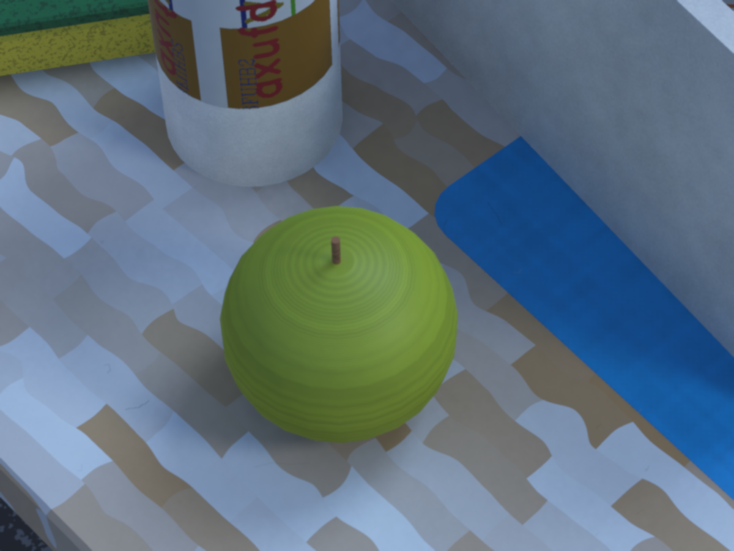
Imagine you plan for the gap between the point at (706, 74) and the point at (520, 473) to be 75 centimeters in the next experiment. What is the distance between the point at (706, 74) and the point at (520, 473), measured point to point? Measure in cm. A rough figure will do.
13
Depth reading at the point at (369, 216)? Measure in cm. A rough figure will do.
60
